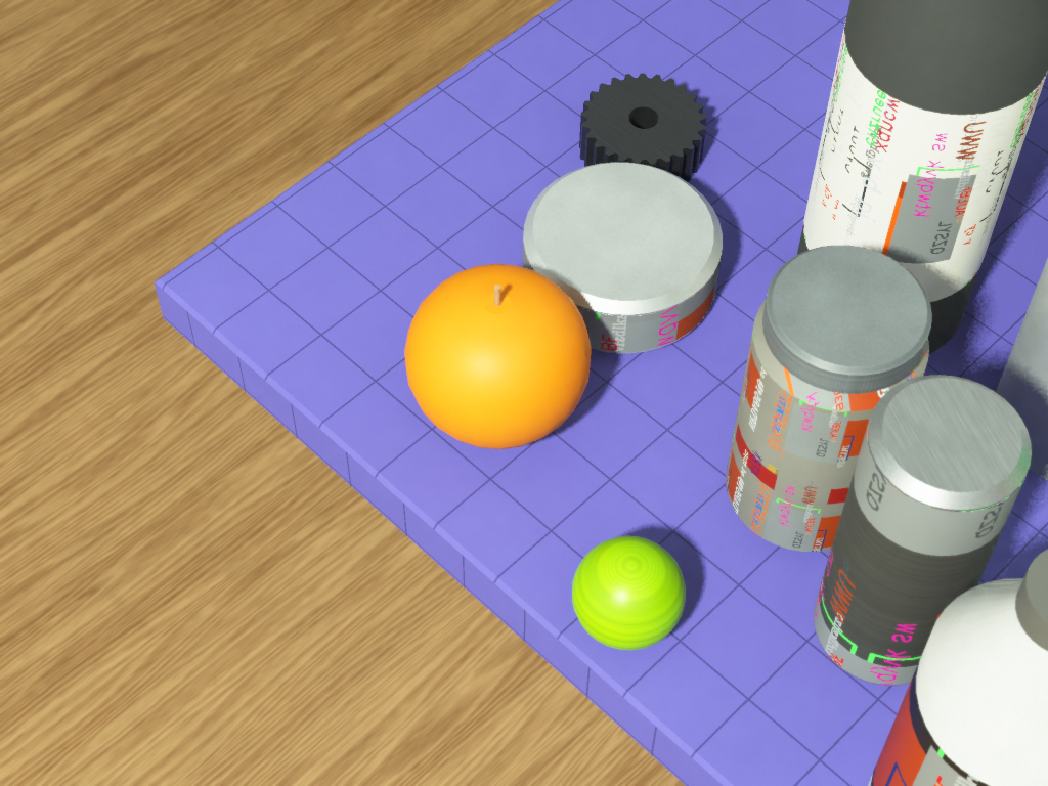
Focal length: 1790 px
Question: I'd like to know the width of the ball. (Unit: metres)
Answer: ~0.042 m

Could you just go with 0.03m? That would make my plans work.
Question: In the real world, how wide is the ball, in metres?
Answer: ~0.042 m

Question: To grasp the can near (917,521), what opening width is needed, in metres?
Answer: ~0.051 m

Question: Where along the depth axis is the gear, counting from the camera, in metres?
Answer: ~0.829 m

